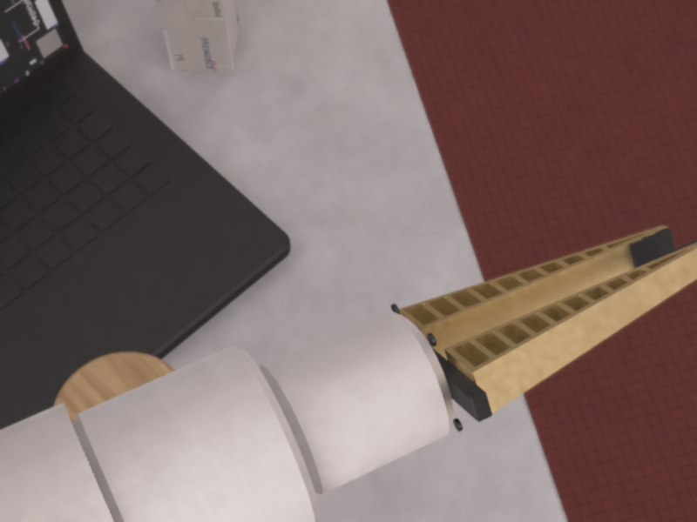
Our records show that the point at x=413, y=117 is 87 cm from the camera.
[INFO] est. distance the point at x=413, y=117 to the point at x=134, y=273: 20.9 cm
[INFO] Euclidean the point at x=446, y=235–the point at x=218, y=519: 41 cm
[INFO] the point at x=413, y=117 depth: 87 cm
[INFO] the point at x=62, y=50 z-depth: 87.8 cm
